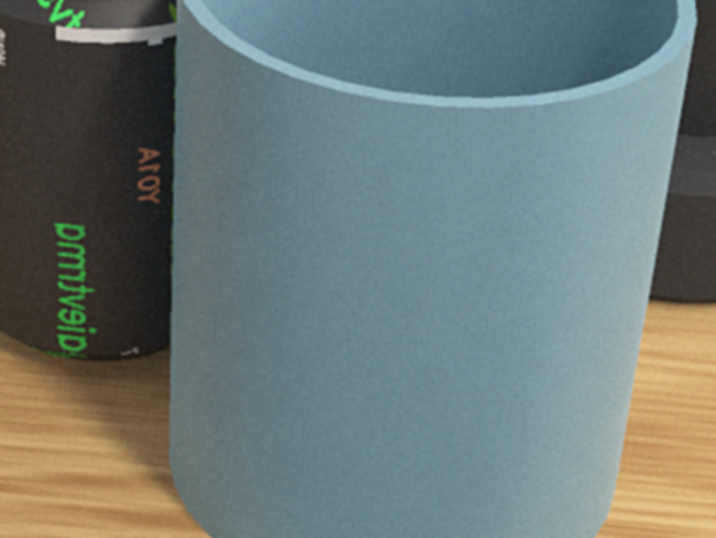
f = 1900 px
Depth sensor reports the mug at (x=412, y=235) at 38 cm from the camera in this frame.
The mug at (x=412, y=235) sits 38 cm from the camera.
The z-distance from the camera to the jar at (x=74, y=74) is 45 cm.
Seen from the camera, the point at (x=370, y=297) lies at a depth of 39 cm.
